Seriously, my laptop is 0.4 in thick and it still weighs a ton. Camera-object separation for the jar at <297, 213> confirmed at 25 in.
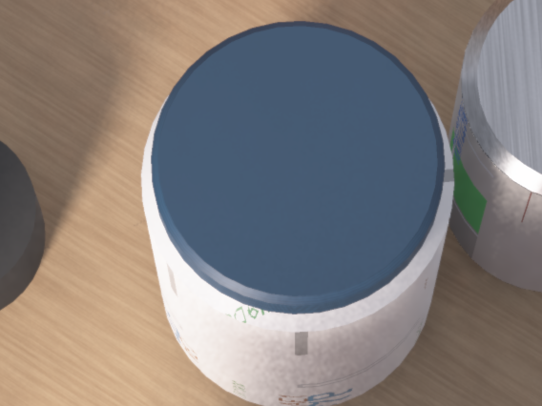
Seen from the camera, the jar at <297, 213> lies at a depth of 25 in.
